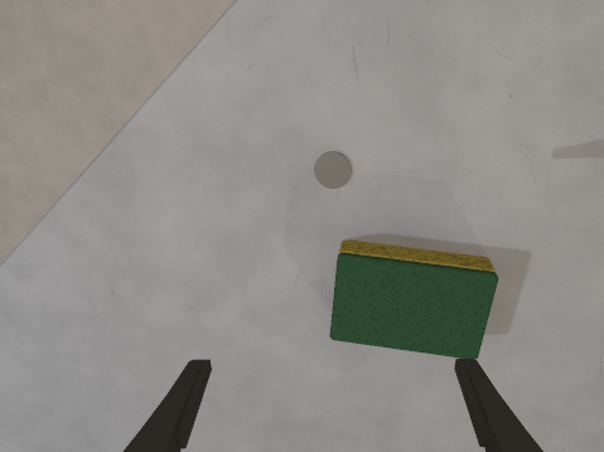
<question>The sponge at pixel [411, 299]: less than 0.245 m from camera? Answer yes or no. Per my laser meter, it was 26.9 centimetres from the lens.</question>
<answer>No</answer>
